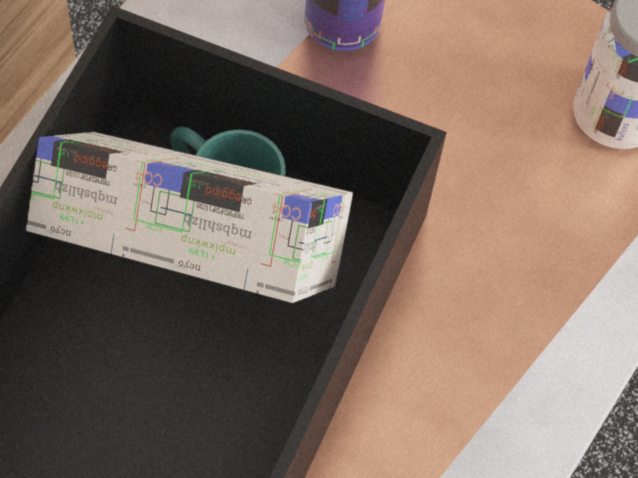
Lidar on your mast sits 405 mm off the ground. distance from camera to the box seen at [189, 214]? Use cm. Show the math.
Real size ≈ 21.8 cm
Endpoints: (33, 180), (341, 251)
Size in pixels = sqrt((341 - 33)^2 + (251 - 180)^2) = 316 px
Focal length ≈ 1500 px
Depth = focal length * real size / size in pixels = 1500 * 21.8 / 316 = 103.5 cm
